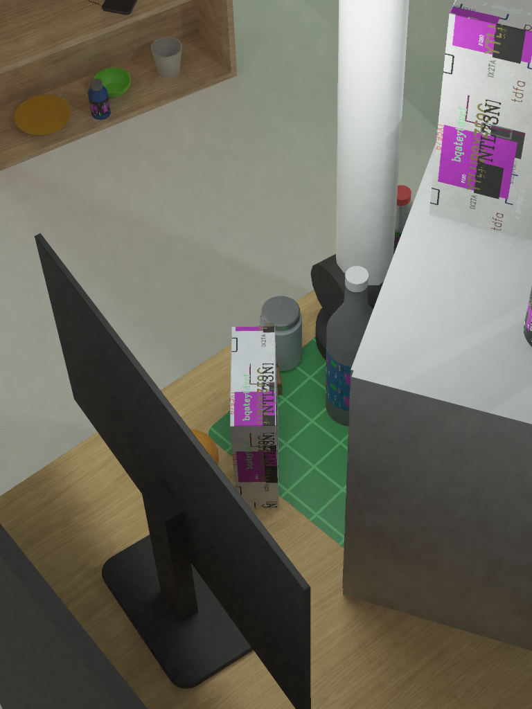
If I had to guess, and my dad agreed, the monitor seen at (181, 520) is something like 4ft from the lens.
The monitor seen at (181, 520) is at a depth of 5.5ft.
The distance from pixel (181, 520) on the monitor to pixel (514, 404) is 1.4ft.
